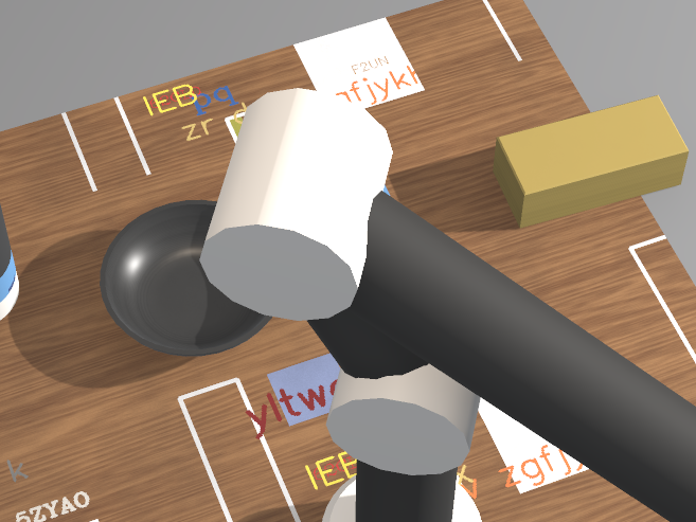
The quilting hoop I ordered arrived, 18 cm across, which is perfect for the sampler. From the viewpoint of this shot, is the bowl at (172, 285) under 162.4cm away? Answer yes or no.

Yes

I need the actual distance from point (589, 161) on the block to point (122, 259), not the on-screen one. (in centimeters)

Around 26.8cm

